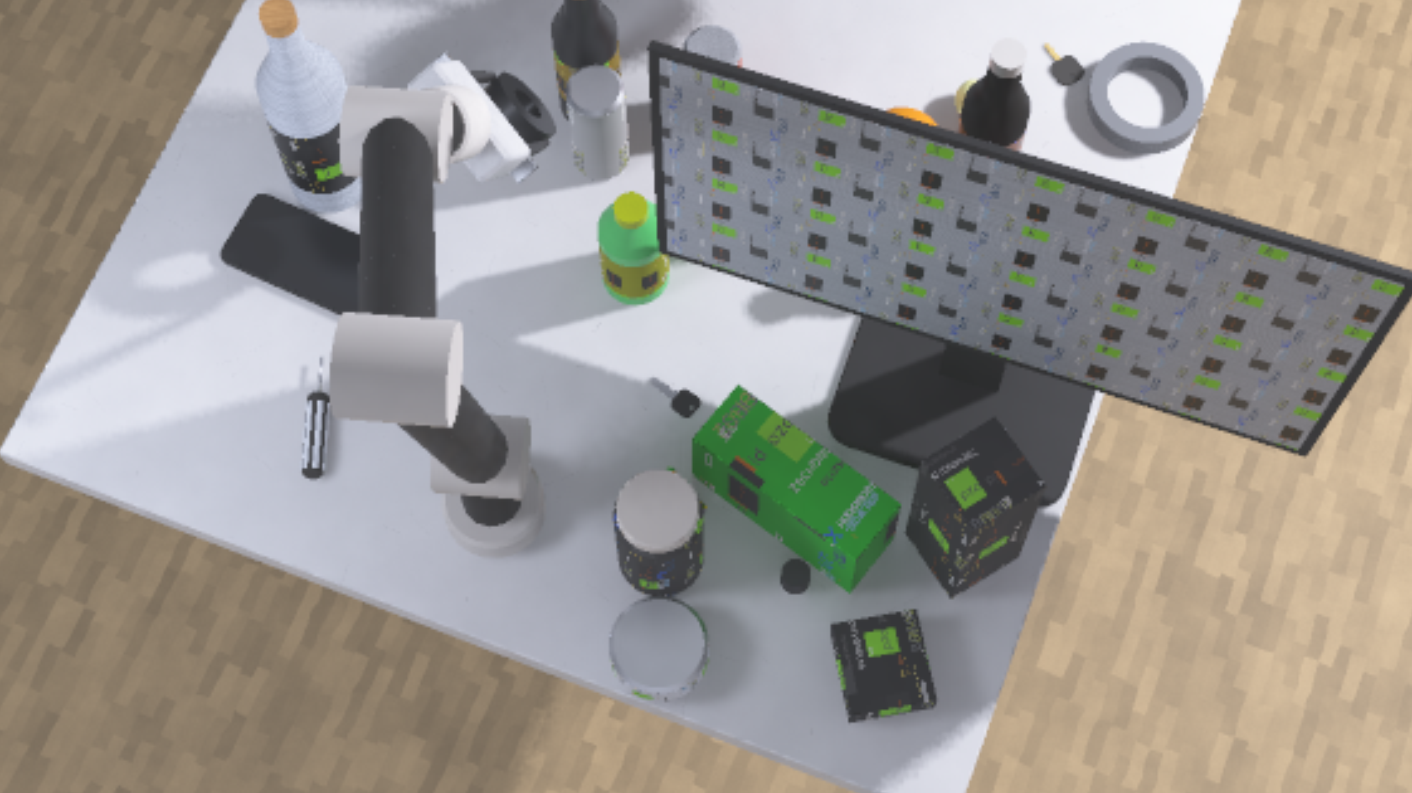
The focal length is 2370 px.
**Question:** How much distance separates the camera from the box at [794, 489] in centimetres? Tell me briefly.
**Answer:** About 199 centimetres.

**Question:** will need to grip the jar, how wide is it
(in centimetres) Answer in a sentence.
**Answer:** I'd put it at 7 centimetres.

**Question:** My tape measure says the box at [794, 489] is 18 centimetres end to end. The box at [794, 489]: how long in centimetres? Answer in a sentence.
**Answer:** It's 18 centimetres.

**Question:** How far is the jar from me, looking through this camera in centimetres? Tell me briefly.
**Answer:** Depth: 191 centimetres.

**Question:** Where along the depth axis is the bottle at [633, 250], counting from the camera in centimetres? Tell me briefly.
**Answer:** 204 centimetres.

